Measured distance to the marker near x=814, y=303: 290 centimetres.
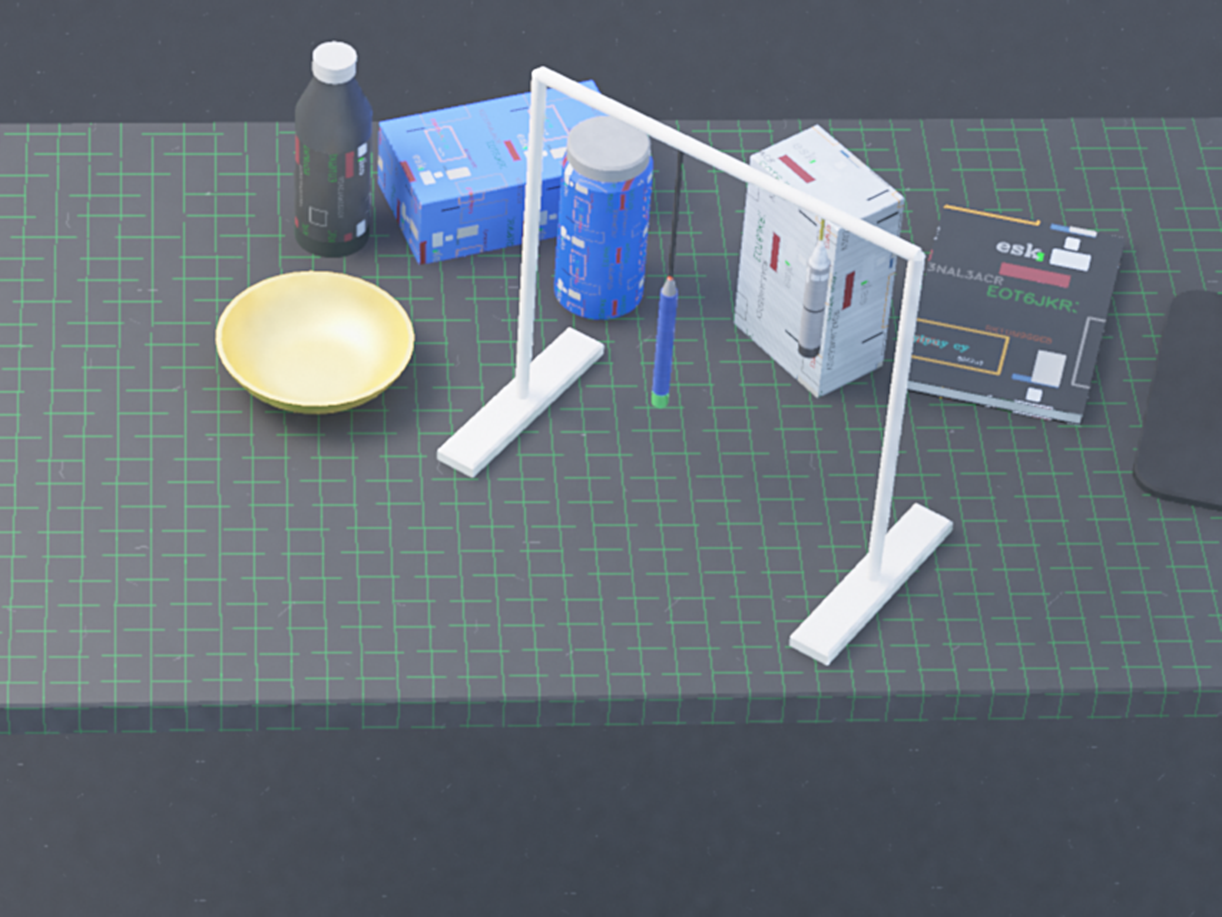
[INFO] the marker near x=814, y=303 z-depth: 290 centimetres
